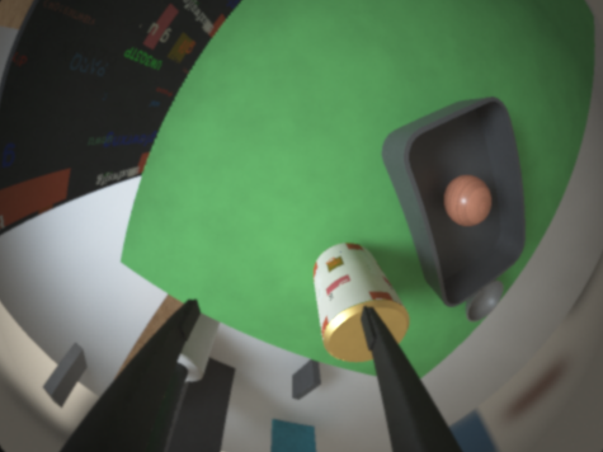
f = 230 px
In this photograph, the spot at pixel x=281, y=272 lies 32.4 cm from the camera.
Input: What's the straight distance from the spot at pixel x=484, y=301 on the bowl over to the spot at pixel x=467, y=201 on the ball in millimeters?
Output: 291 millimeters
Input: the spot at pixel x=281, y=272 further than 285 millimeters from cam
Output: yes
